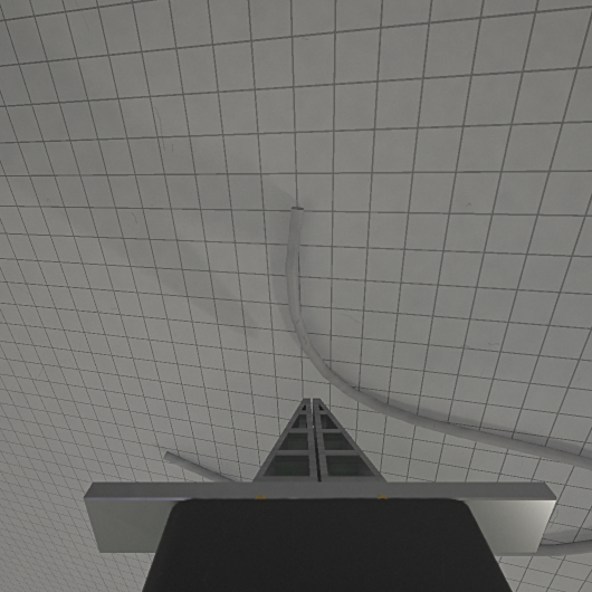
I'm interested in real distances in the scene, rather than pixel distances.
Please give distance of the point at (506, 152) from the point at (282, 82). around 7.6 cm
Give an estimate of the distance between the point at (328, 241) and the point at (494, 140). around 6.2 cm
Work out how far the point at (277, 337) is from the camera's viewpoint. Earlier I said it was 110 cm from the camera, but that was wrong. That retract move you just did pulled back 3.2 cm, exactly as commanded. around 15.9 cm
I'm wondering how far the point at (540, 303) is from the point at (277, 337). around 10.5 cm
